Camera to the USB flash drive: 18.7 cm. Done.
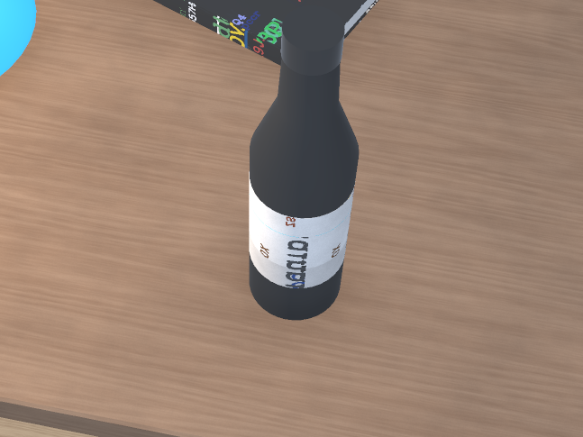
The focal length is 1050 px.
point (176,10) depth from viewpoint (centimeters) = 81.9
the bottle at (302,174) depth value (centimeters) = 54.8
